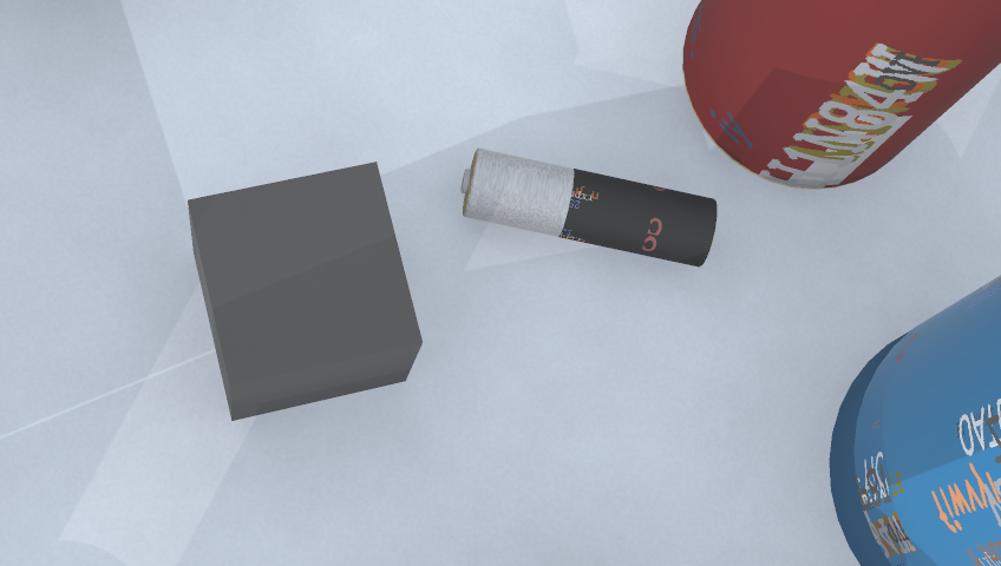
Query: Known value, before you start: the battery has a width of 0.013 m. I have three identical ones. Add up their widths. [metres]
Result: 0.039 m.
